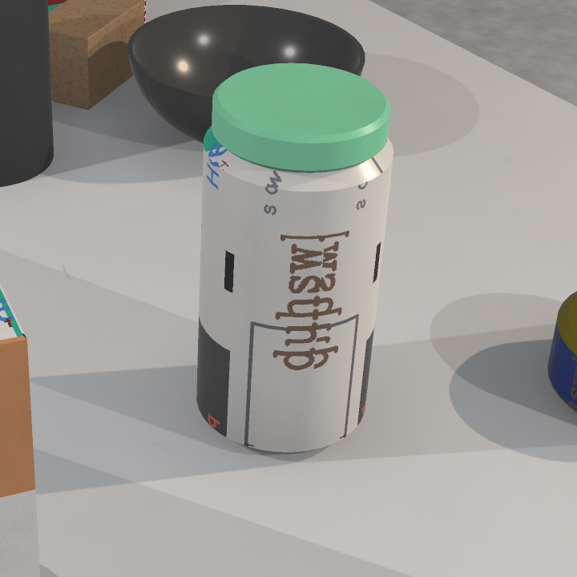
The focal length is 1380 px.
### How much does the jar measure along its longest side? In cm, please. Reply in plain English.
The true length of the jar, not its pixel size, is 15.8cm.

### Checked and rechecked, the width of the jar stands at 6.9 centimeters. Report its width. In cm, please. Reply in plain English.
The jar has a width of 6.9cm.

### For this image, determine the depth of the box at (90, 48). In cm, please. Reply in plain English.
Along the camera's viewing axis, the box at (90, 48) is 79.7cm out.

